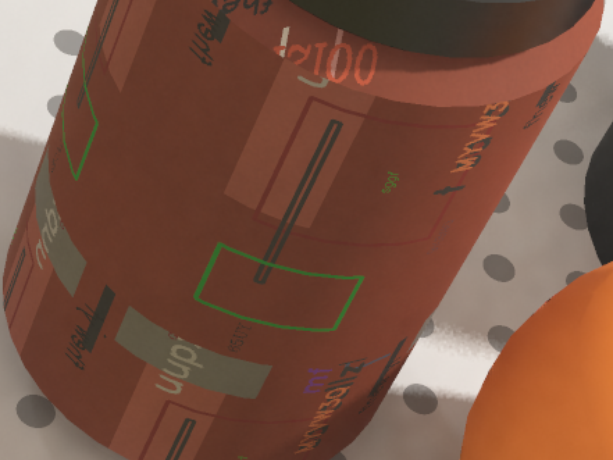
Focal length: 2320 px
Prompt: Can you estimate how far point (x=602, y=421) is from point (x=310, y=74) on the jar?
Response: 2.8 inches

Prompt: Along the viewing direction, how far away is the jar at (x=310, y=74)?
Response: 12.3 inches

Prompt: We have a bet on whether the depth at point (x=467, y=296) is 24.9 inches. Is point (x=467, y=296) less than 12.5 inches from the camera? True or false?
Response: false

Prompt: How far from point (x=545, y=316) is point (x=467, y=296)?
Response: 2.8 inches

